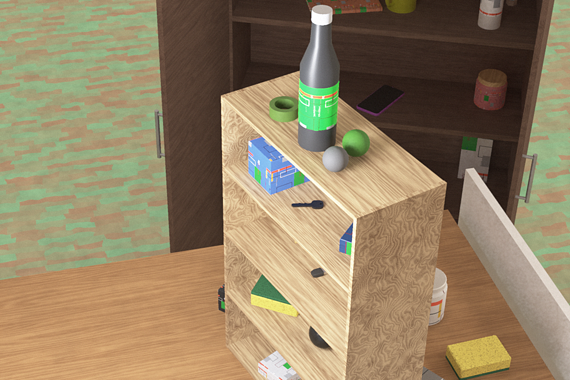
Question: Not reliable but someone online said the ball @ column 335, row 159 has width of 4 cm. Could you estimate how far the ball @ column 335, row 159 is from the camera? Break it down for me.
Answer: True size ≈ 3.9 cm
Opposite edges: (322, 159), (348, 159)
Apparent size = 348 - 322 = 26 px
Focal length ≈ 1120 px
Depth = focal length × true size / apparent size = 1120 × 3.9 / 26 = 168.0 cm
